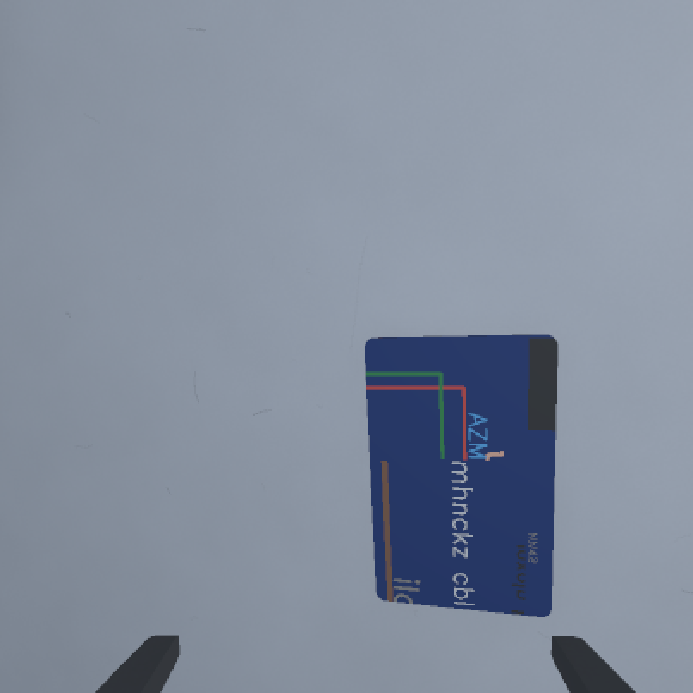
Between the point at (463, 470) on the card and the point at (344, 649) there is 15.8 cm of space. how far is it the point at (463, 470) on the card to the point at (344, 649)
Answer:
15.8 cm
